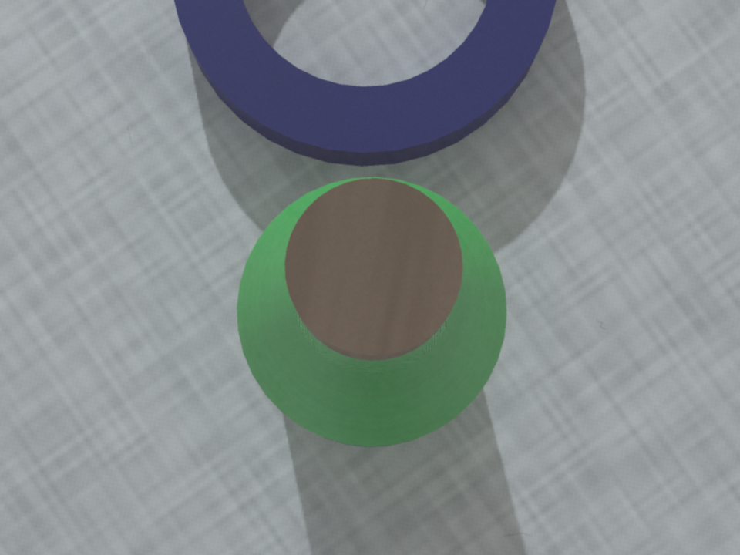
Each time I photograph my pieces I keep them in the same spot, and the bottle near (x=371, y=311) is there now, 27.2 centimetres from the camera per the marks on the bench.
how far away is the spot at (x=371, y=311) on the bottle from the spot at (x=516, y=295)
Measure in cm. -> I get 22.3 centimetres.
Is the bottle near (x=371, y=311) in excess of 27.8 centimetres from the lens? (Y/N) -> N
